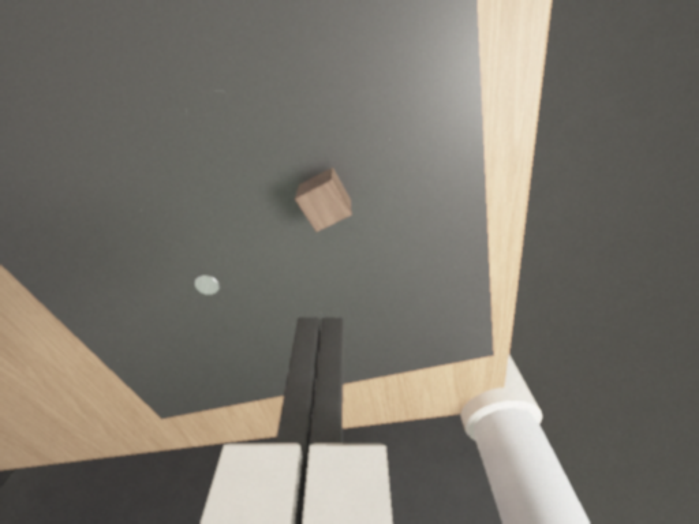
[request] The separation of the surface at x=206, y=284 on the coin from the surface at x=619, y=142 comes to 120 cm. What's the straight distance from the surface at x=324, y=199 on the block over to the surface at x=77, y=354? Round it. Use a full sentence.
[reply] As the crow flies, the surface at x=324, y=199 on the block to the surface at x=77, y=354 is 27 cm.
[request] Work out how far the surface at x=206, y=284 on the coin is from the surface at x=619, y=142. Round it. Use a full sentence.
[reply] The straight-line distance between the surface at x=206, y=284 on the coin and the surface at x=619, y=142 is 120 cm.
